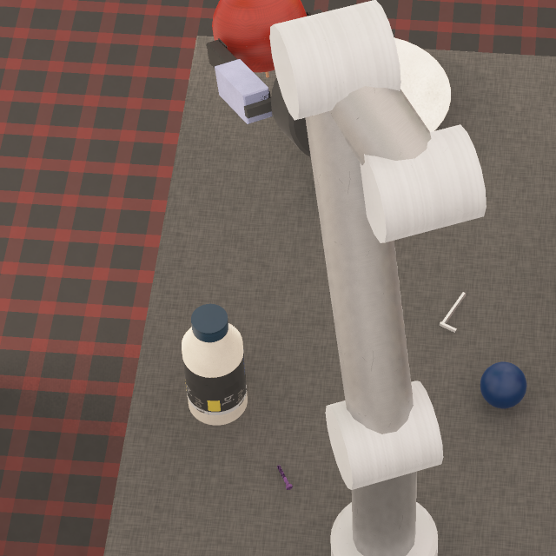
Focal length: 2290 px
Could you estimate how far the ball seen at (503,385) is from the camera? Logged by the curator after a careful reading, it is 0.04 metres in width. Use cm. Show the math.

True size = 4.0 cm (as stated)
Edges: (480, 385), (526, 385)
Apparent size = 526 − 480 = 46 px
Distance = focal length × true size / apparent size = 2290 × 4.0 / 46 = 199.1 cm
